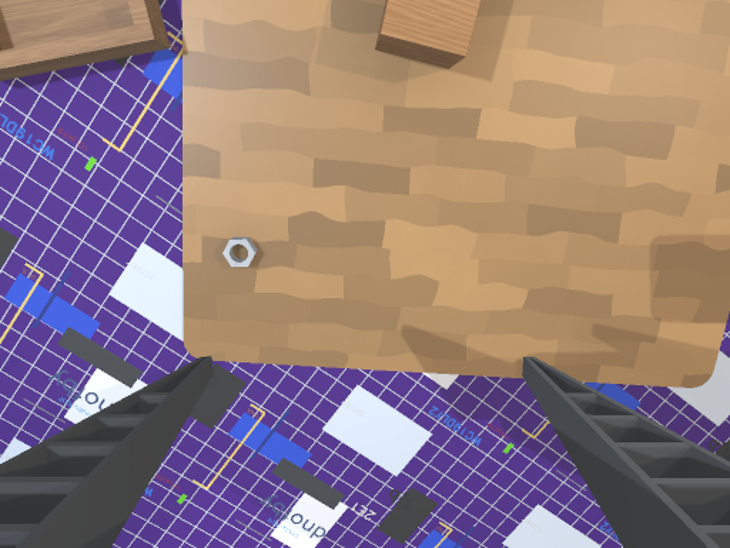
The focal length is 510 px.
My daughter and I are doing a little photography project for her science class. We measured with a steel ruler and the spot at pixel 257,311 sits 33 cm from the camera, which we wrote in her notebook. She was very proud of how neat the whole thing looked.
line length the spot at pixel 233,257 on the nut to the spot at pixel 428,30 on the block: 17 cm
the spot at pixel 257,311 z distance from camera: 33 cm
